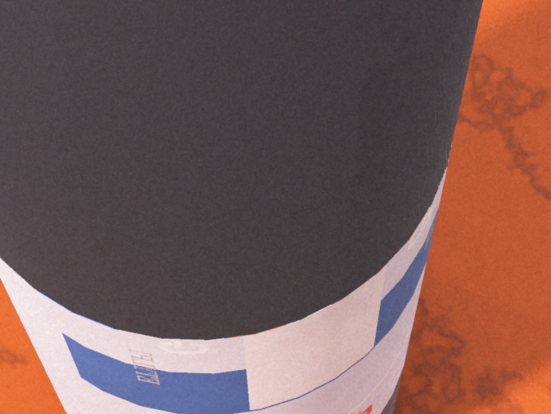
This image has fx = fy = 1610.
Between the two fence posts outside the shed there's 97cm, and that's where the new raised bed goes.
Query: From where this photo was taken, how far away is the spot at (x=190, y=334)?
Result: 26cm
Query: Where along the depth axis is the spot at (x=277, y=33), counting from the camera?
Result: 18cm
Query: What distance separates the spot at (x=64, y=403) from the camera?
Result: 36cm
